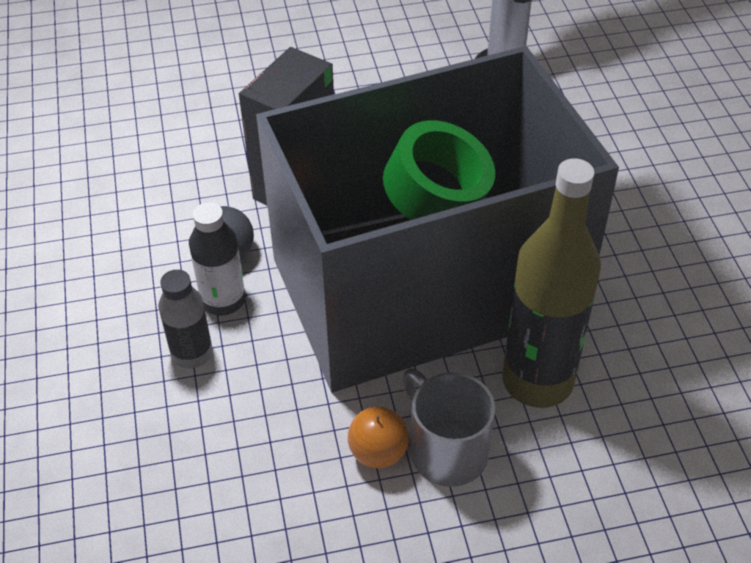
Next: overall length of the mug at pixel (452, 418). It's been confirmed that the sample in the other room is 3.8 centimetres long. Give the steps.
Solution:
Depth ~ 105.0 cm
Endpoints: (449, 372), (449, 486)
Apparent span = 486 - 372 = 114 px
Focal length ~ 1080 px
Physical span = depth * apparent span / focal length = 105.0 * 114 / 1080 = 11.1 cm
